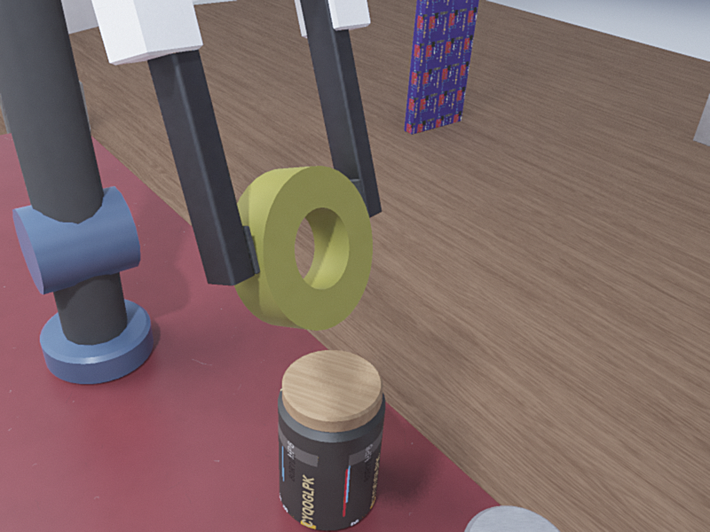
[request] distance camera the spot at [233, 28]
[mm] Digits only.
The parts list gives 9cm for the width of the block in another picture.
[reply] 4264
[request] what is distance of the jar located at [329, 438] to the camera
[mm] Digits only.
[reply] 481
